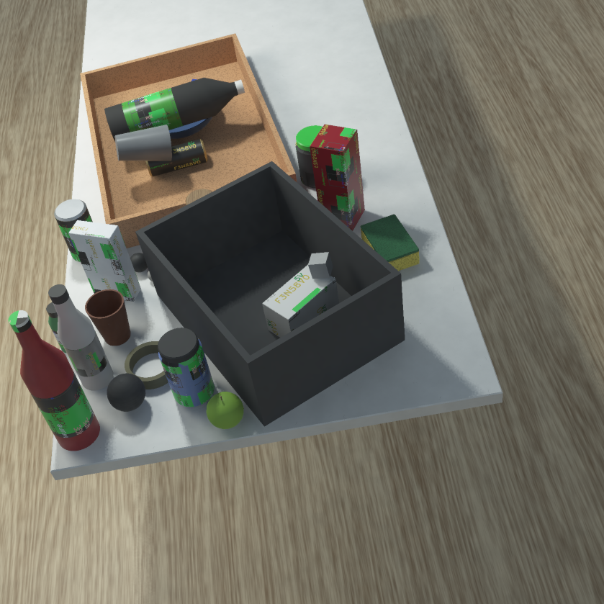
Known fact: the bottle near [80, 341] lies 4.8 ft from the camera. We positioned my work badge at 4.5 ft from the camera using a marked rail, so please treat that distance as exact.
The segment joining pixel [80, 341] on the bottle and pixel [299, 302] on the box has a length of 1.2 ft.
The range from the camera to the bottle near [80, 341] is 4.8 ft.
